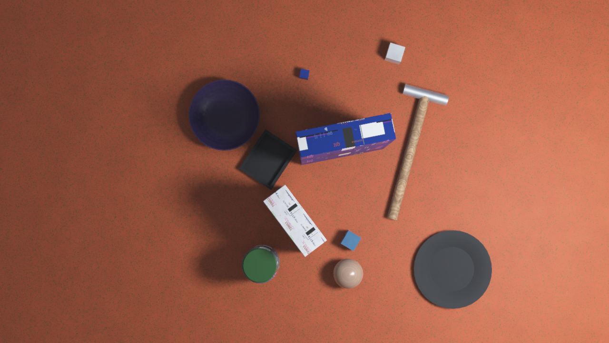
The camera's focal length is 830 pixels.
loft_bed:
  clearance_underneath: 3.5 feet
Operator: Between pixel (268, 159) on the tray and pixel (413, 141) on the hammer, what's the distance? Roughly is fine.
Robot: 1 foot
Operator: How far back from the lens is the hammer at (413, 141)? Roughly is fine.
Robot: 7 feet
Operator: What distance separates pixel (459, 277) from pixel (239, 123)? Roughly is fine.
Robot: 2 feet
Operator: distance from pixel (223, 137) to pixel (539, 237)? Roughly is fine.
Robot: 3 feet
